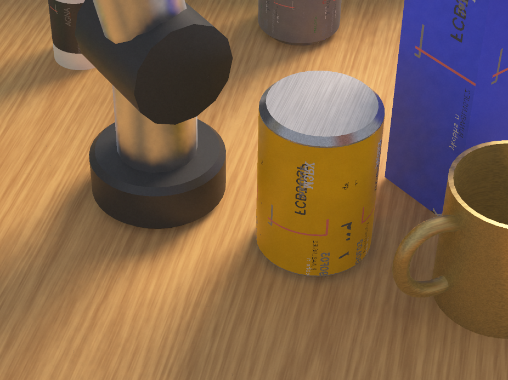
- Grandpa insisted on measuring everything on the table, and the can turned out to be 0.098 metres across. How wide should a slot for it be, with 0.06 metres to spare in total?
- 0.158 metres.
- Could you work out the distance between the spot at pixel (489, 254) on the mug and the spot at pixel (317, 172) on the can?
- About 0.147 metres.
